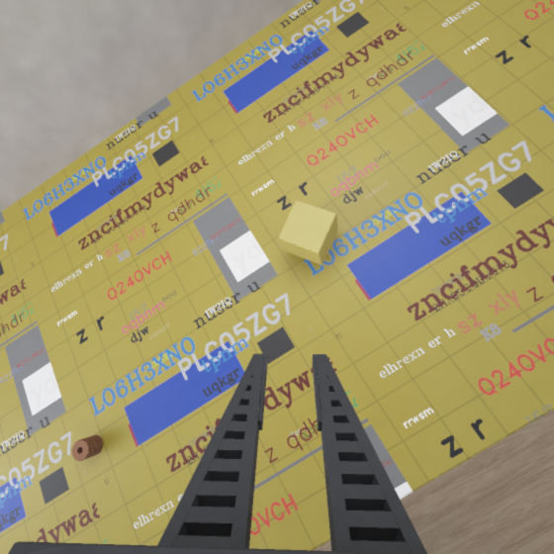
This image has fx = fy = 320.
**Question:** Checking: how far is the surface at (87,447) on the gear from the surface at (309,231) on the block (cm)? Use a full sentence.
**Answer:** From the surface at (87,447) on the gear to the surface at (309,231) on the block it is 30.9 cm.

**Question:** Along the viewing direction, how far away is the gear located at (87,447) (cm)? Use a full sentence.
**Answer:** The depth of the gear located at (87,447) is 32.3 cm.

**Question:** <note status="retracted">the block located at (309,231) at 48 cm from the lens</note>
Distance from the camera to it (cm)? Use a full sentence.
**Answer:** The z-distance from the camera to the block located at (309,231) is 30.3 cm.

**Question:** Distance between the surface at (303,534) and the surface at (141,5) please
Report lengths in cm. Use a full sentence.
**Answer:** As the crow flies, the surface at (303,534) to the surface at (141,5) is 69.2 cm.

